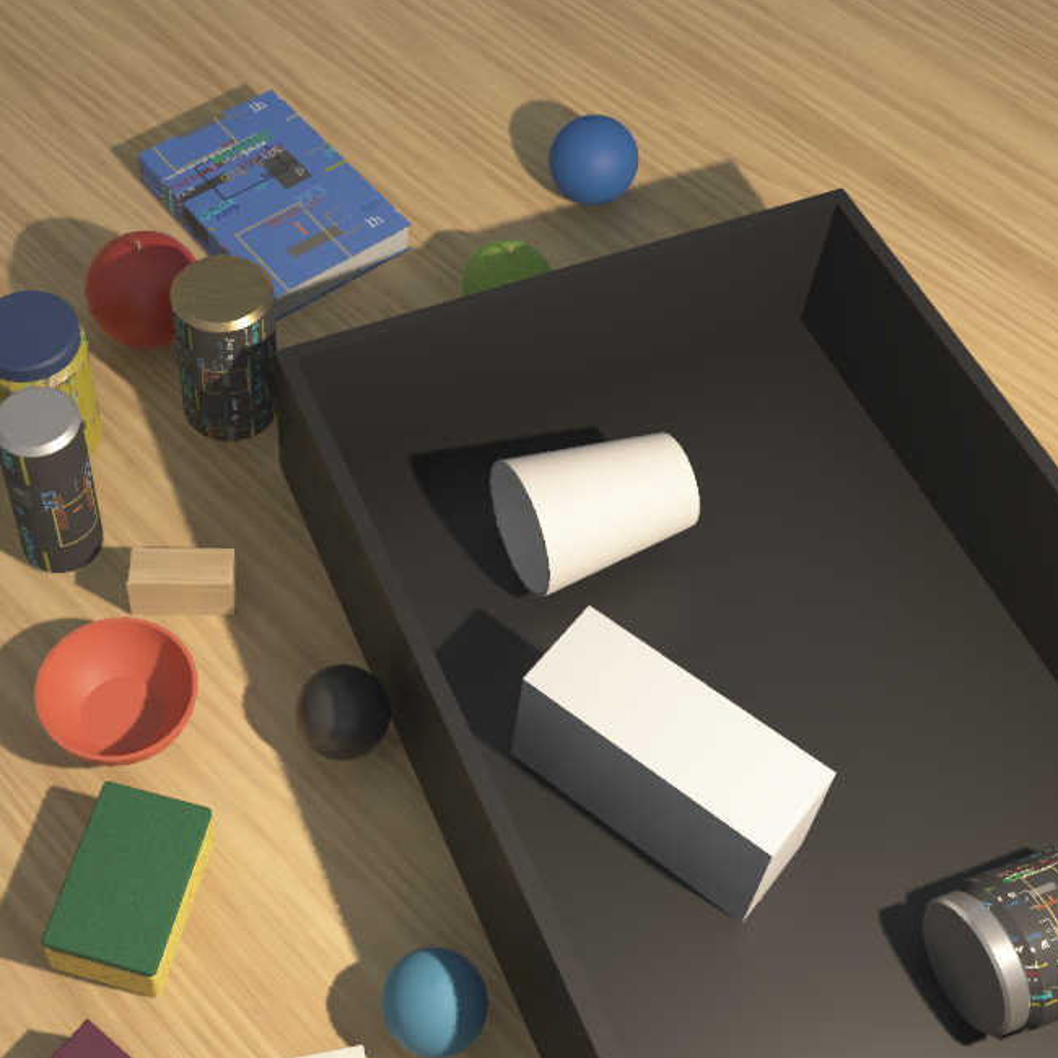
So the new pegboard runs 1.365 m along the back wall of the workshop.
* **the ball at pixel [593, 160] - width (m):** 0.064
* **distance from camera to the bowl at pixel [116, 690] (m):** 1.086
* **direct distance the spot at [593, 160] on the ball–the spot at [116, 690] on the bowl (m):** 0.521
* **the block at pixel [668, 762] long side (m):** 0.168
